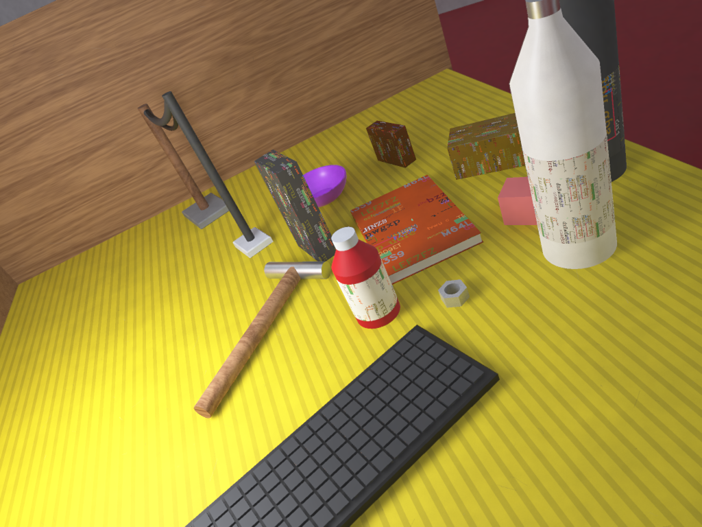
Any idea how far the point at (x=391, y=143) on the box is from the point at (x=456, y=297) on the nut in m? Approx. 0.42 metres
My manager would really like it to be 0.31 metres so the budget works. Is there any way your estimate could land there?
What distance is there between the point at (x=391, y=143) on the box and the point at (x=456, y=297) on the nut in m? Approx. 0.42 metres
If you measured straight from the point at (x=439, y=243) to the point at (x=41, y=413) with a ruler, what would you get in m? Approx. 0.65 metres
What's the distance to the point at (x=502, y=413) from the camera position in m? Approx. 0.56 metres
